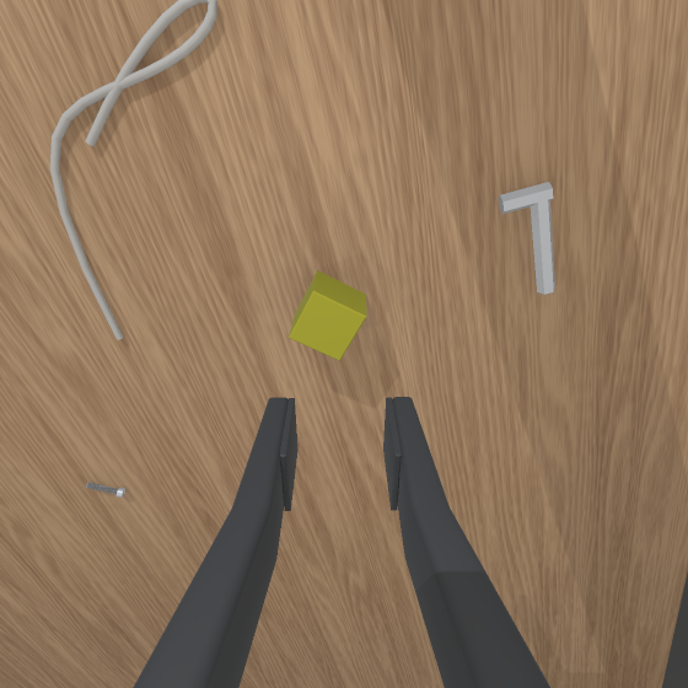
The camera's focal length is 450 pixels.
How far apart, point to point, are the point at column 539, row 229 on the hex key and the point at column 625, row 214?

4.4 cm

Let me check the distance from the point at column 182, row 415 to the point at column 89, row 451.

7.5 cm

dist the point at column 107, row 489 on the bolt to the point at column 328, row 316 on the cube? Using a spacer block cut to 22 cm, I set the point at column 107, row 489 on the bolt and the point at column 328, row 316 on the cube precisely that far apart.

22 cm

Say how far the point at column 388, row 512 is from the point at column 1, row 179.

30.5 cm

